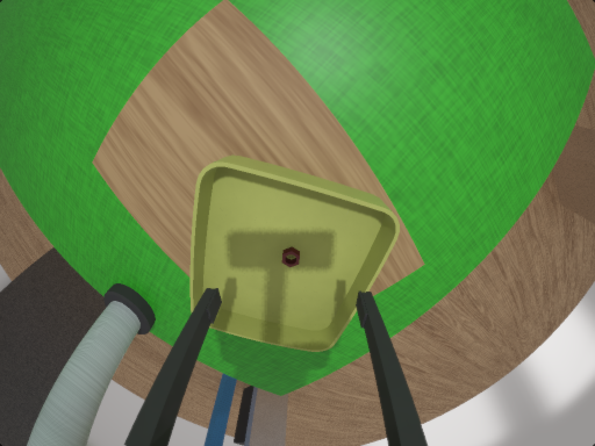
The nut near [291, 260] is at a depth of 21.8 cm.
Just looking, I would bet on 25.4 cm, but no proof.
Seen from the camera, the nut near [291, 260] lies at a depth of 21.8 cm.
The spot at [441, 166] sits 18.2 cm from the camera.
